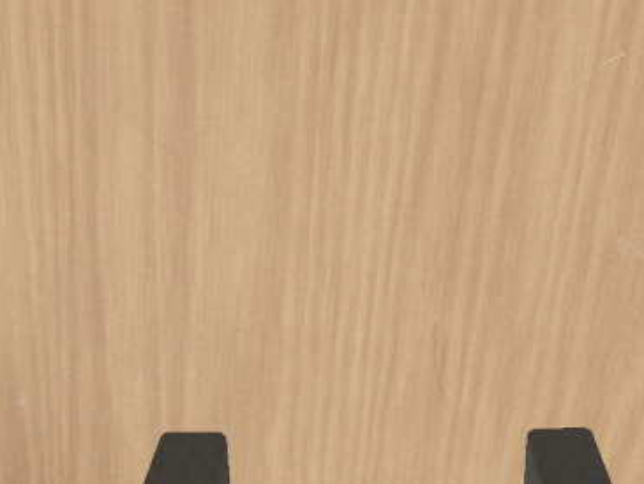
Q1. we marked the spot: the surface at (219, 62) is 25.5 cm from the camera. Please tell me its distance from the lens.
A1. 25.5 cm

